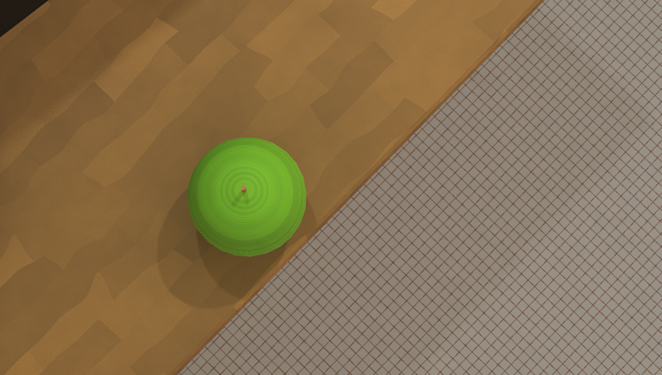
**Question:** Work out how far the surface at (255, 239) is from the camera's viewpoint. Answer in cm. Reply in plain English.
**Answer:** The camera is 75.2 centimeters from the surface at (255, 239).

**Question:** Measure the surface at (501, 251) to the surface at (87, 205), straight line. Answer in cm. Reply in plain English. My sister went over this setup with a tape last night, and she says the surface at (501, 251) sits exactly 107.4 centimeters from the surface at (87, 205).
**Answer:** I get 107.4 centimeters.

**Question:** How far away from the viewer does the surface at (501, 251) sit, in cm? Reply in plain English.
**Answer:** That's 188.5 centimeters.

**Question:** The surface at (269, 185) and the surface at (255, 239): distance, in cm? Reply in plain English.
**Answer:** Straight line: 3.3 centimeters.

